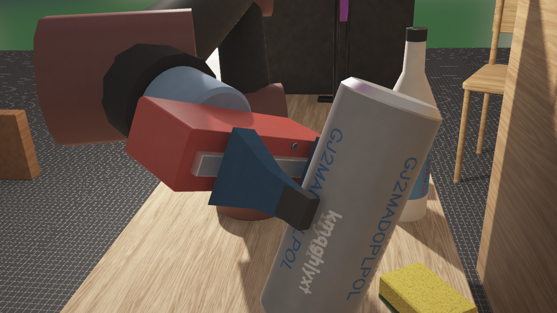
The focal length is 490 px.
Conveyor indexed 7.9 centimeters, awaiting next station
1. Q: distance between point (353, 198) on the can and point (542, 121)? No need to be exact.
106 centimeters
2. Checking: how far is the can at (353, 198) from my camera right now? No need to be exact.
23 centimeters
